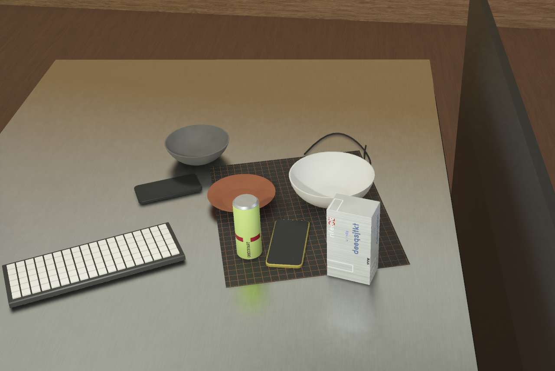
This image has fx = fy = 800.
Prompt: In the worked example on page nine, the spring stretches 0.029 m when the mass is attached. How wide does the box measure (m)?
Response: 0.1 m

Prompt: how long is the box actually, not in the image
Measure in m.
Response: 0.17 m

